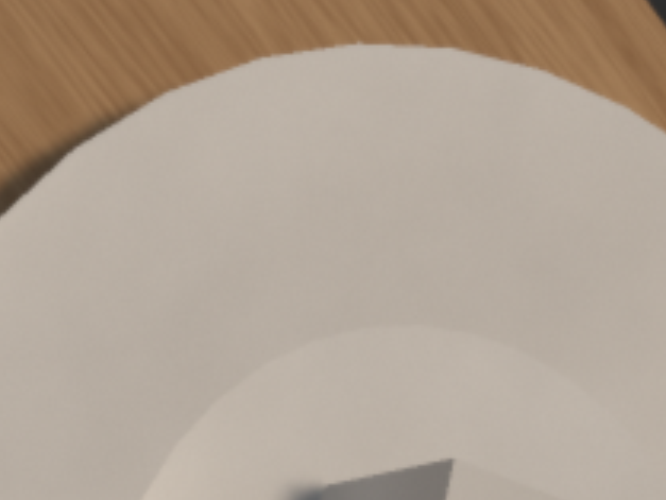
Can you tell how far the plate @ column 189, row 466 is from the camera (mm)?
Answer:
289
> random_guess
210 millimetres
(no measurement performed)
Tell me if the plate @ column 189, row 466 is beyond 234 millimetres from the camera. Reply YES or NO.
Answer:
YES.
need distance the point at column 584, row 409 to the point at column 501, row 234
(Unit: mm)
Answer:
44
